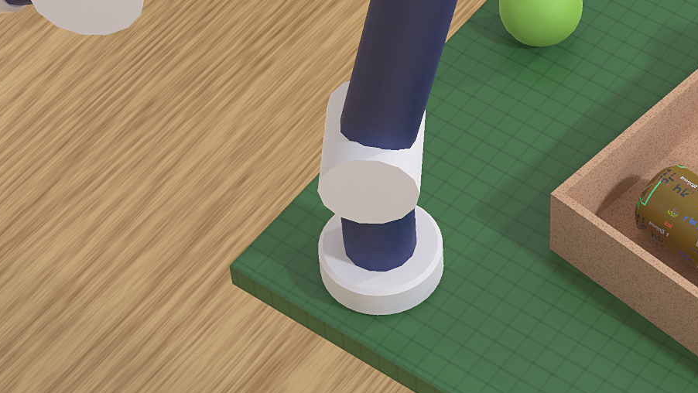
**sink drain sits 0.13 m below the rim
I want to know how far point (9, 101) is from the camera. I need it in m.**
2.9 m

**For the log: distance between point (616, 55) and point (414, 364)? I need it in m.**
0.39 m

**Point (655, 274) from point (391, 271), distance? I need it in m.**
0.22 m

